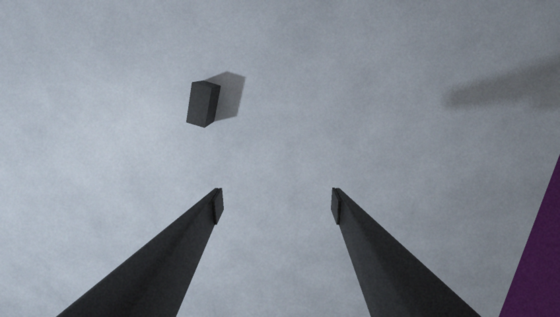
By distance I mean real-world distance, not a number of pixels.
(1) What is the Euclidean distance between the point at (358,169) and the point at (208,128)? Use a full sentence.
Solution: Going straight from the point at (358,169) to the point at (208,128) covers 20 cm.
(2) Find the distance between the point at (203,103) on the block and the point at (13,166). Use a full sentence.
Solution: The segment joining the point at (203,103) on the block and the point at (13,166) has a length of 32.1 cm.
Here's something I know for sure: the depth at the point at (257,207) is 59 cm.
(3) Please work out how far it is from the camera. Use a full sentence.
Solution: The depth at the point at (257,207) is 59 cm.
